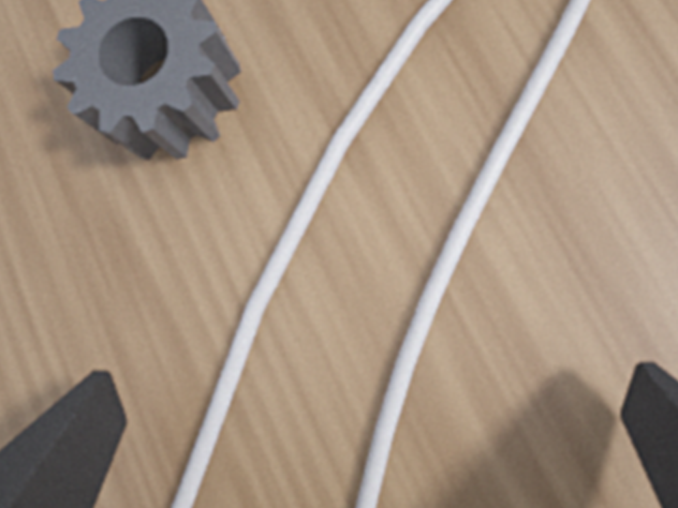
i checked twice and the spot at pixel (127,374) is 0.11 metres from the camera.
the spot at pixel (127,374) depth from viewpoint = 0.11 metres.
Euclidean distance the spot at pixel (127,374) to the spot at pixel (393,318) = 0.06 metres.
